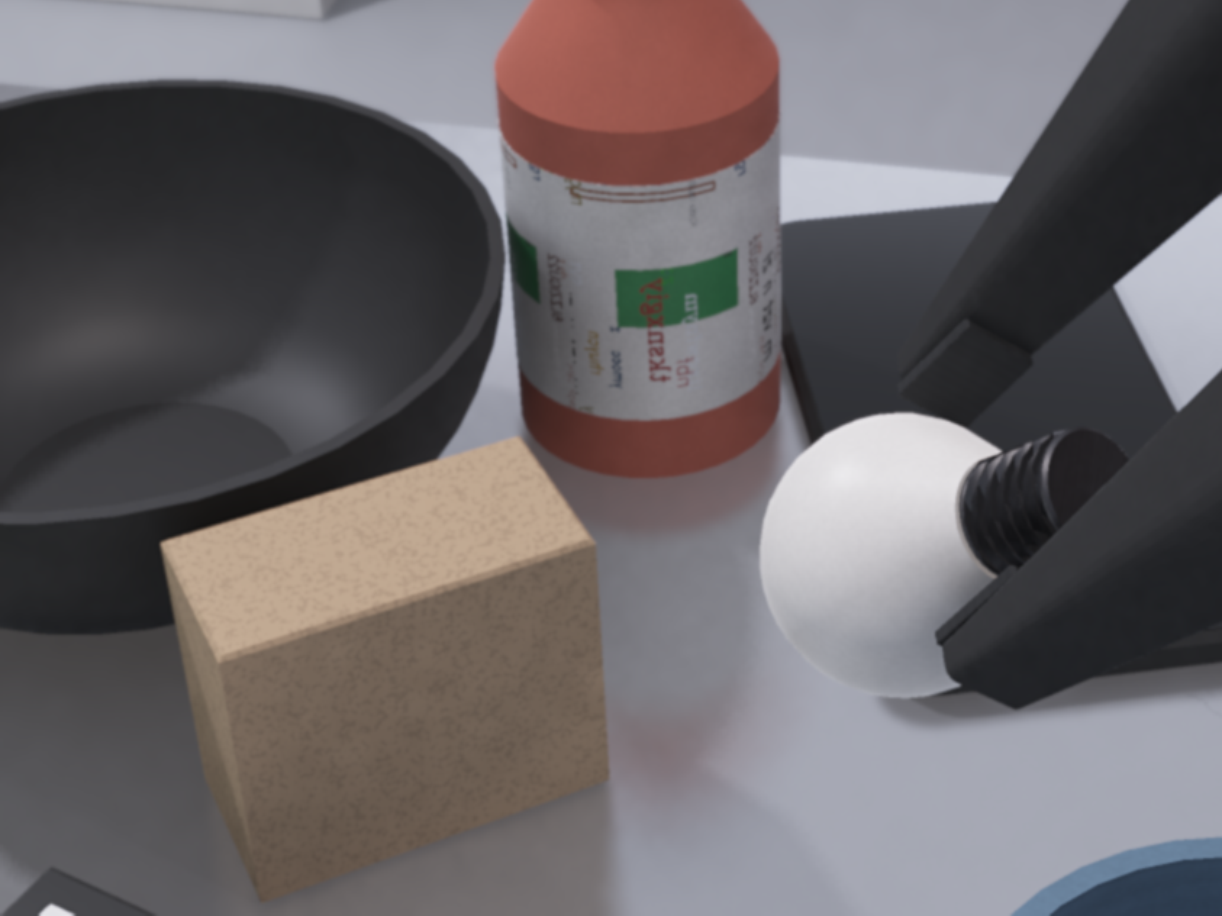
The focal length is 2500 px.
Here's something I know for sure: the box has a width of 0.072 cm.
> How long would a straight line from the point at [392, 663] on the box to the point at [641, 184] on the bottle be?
Looks like 0.114 m.
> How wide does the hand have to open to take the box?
It looks closer to 0.072 m, so I'd double-check that 0.072 cm.
